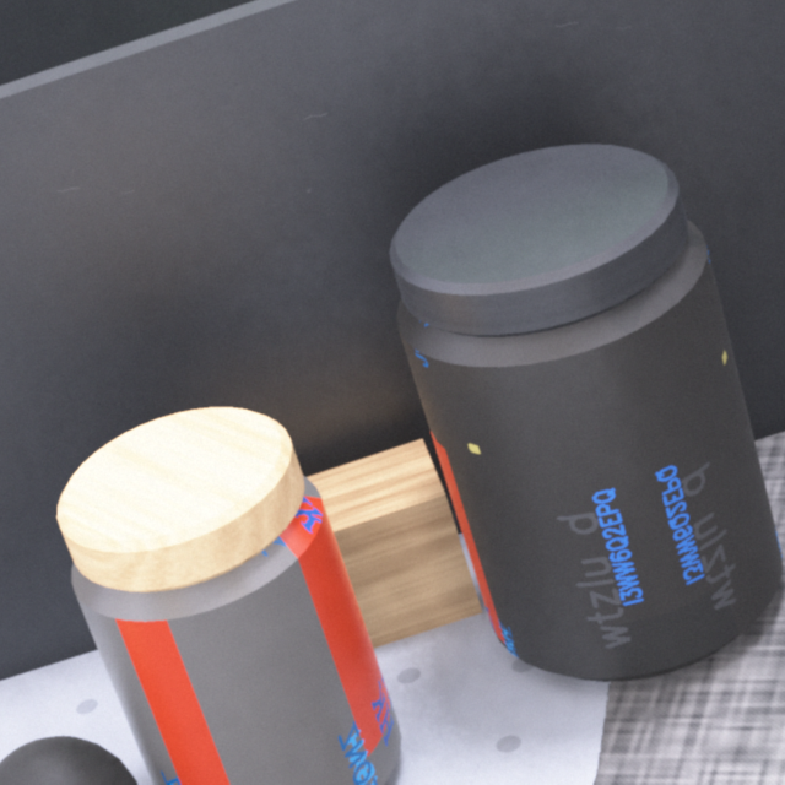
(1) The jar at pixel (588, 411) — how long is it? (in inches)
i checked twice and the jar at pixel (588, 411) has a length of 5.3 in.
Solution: 5.3
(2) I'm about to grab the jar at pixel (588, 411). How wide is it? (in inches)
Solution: 3
